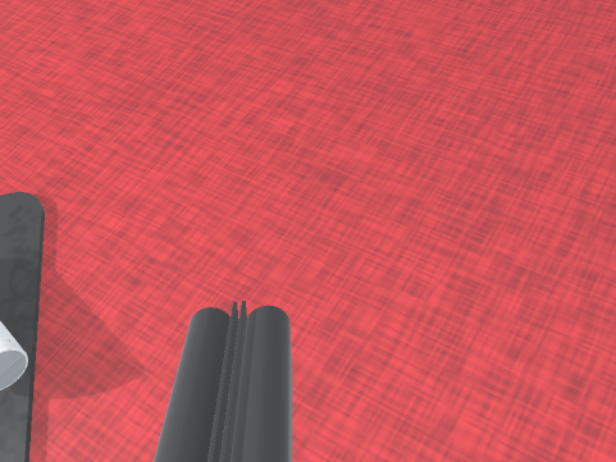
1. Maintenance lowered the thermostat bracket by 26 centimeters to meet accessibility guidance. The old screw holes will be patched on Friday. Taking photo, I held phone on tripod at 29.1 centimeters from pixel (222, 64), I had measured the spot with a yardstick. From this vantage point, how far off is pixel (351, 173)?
24.3 centimeters
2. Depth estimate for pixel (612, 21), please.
27.1 centimeters
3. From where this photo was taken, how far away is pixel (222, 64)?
29.1 centimeters
